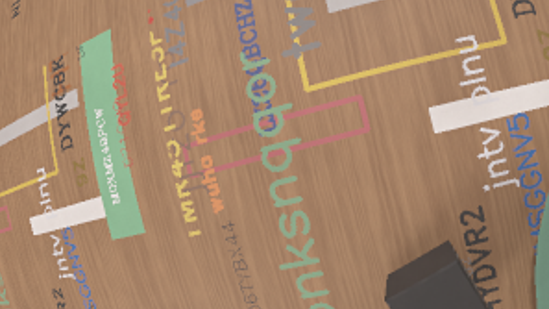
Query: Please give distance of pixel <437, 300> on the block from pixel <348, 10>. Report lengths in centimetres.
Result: 15.1 centimeters
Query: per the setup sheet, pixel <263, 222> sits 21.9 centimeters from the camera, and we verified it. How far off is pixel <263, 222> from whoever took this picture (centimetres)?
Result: 21.9 centimeters
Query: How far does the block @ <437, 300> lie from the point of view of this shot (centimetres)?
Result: 15.6 centimeters
